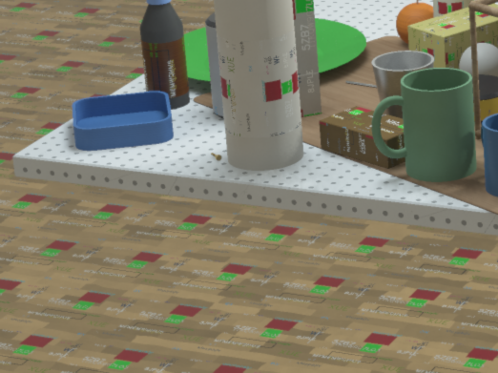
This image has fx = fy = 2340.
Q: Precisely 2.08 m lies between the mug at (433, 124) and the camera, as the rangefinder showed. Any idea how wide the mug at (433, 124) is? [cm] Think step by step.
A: Distance = 208.0 cm (from the question)
Opposite edges: (371, 128), (473, 123)
Size in the image = √((473 - 371)² + (128 - 123)²) = 102 px
Physical size = distance × size in the image / focal length = 208.0 × 102 / 2340 = 9.1 cm
